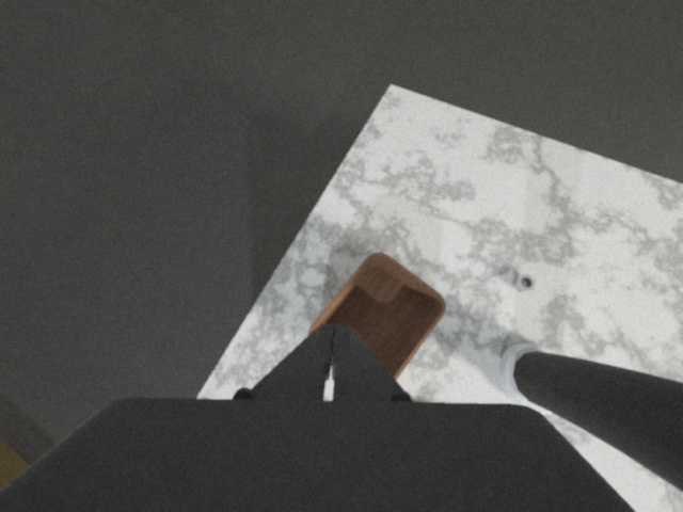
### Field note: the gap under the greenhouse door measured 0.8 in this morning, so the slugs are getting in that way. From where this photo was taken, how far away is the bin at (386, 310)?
16 in

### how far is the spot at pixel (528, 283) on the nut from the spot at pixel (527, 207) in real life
5.5 in

